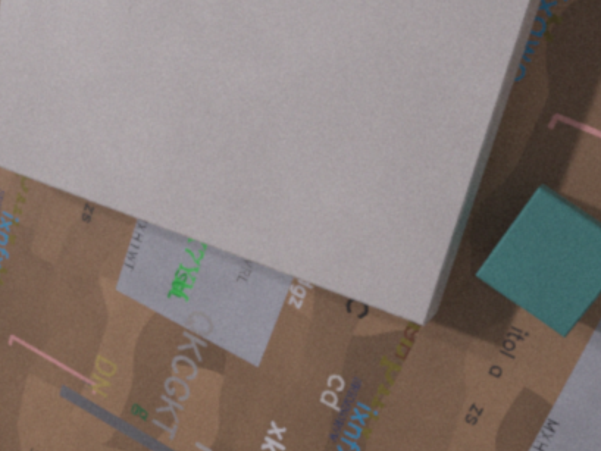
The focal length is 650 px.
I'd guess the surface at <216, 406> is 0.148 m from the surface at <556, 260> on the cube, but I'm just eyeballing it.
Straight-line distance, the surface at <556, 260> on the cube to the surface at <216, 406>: 0.171 m.
